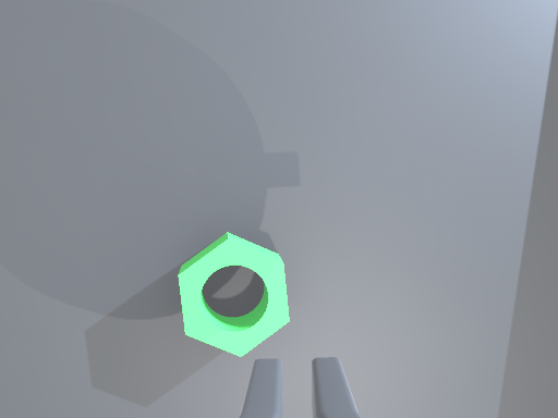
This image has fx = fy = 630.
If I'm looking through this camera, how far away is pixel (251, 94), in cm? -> About 20.3 centimetres.
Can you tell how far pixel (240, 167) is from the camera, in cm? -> The camera is 20.5 centimetres from pixel (240, 167).
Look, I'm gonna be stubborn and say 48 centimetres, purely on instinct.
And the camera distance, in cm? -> Roughly 20.5 centimetres from the viewpoint.
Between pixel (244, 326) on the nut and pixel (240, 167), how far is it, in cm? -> Straight line: 5.1 centimetres.
